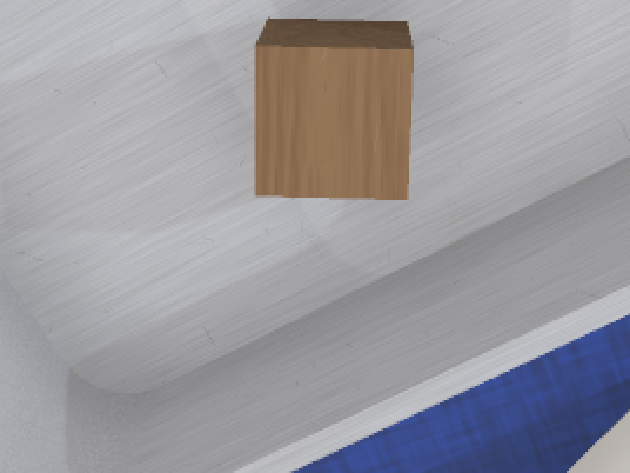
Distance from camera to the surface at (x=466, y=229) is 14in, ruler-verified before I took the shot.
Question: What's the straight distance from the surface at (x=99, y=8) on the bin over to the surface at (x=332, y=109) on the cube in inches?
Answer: approx. 3.5in

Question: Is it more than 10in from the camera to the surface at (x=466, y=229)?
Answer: yes

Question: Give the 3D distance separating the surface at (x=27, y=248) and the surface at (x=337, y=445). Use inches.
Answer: approx. 5.3in

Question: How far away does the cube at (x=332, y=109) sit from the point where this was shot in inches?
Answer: approx. 11.7in

